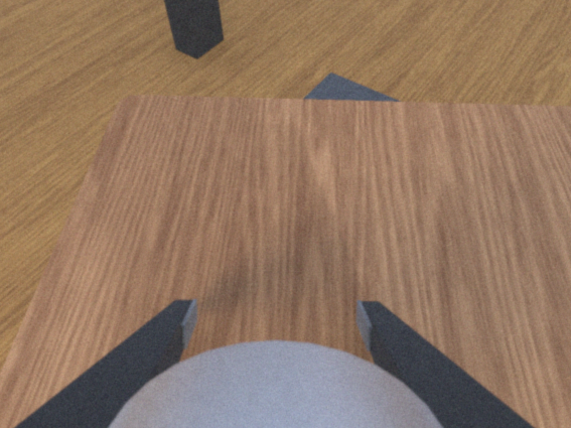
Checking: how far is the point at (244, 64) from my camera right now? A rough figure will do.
1.75 metres
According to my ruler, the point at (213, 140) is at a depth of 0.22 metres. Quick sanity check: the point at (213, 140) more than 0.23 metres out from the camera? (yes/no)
No
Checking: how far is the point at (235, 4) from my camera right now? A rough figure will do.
1.86 metres
